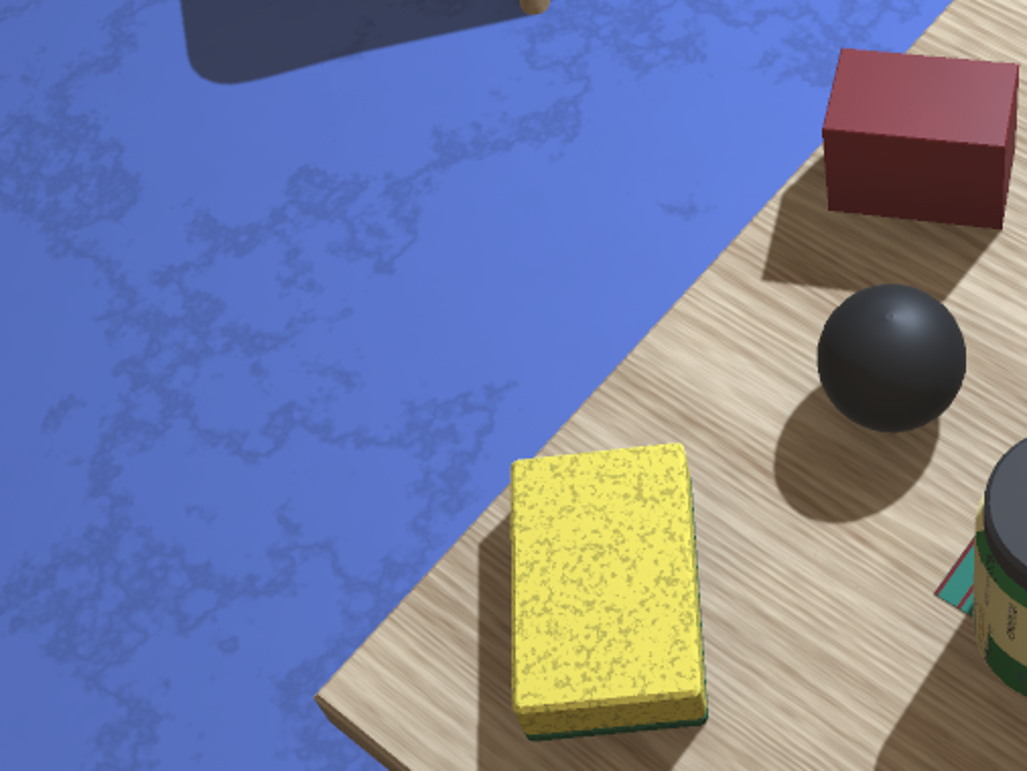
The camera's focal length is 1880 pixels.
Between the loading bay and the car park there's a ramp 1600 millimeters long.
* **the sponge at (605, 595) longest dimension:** 111 millimeters
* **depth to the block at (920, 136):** 791 millimeters
